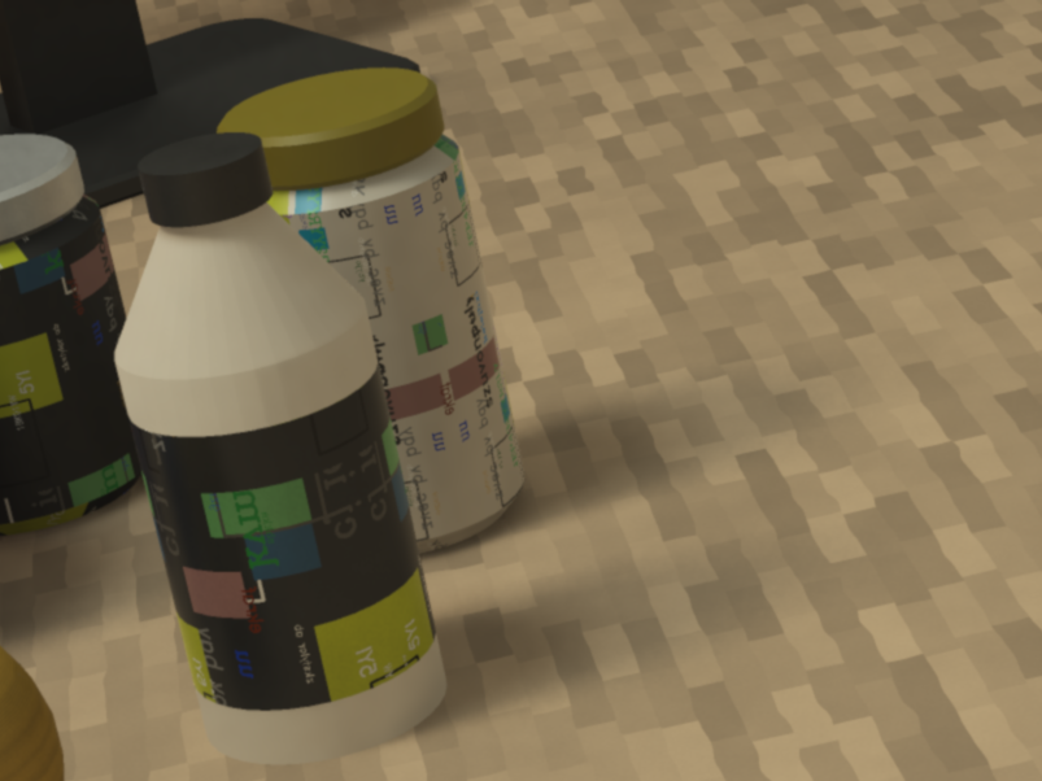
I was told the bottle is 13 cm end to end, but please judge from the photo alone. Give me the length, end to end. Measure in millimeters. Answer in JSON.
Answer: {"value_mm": 154}
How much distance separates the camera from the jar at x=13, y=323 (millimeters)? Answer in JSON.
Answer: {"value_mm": 1026}
